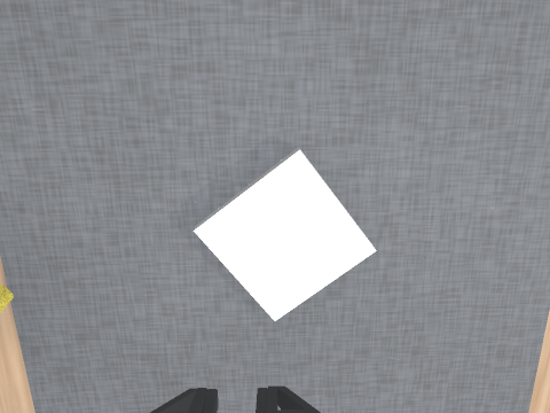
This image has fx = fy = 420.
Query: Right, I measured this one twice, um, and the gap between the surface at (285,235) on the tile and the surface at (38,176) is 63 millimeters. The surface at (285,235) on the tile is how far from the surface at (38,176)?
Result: Based on your figure, 63 millimeters.
